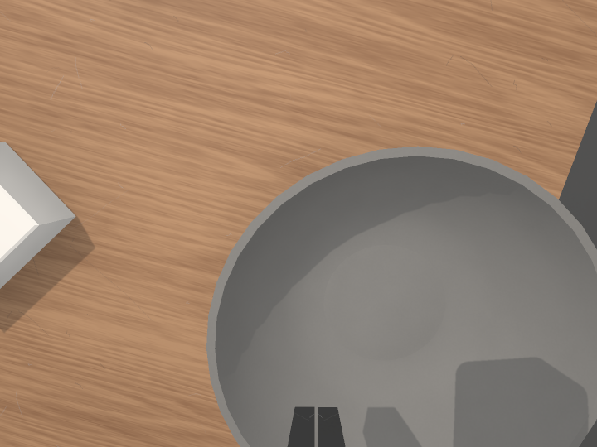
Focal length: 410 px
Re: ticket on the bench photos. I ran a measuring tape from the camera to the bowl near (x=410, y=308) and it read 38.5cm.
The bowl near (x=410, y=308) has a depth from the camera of 38.5cm.
